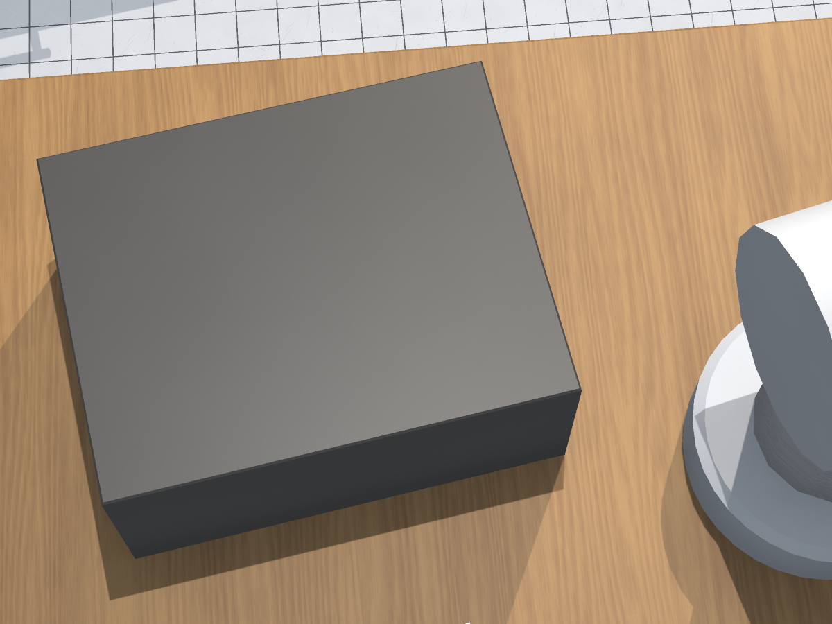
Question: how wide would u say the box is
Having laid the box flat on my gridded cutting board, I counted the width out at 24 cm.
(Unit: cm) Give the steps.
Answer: Actual size = 24.0 cm, as given
Answer: 24.0 cm
